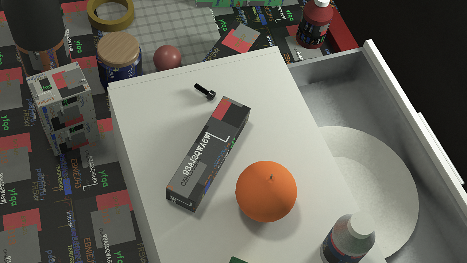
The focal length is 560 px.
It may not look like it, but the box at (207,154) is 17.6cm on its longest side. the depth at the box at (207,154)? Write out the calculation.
Actual size = 17.6 cm, as given
Endpoints: (177, 204), (237, 102)
Size in the image = √((237 - 177)² + (204 - 102)²) = 118 px
Depth = focal length × actual size / size in the image = 560 × 17.6 / 118 = 83.5 cm
